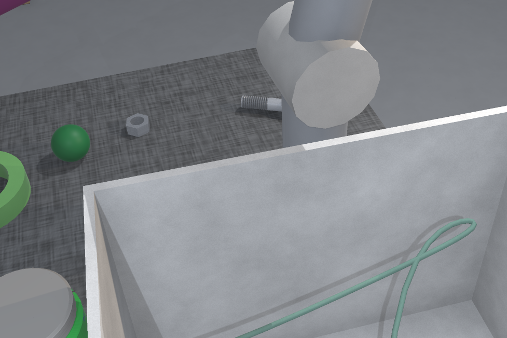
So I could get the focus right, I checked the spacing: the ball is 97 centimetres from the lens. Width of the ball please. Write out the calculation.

Distance ≈ 97.0 cm (from the question)
Edges: (51, 143), (90, 143)
Apparent size = 90 - 51 = 39 px
Focal length ≈ 640 px
True size = distance · apparent size / focal length = 97.0 · 39 / 640 = 5.9 cm
